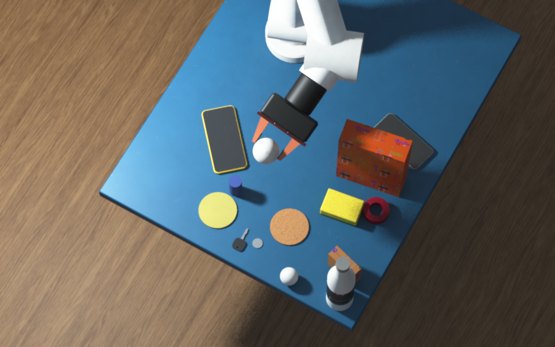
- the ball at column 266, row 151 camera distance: 3.55 metres
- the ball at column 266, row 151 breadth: 0.06 metres
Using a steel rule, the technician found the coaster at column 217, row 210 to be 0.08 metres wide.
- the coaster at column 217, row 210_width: 0.08 metres
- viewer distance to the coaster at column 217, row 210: 3.54 metres
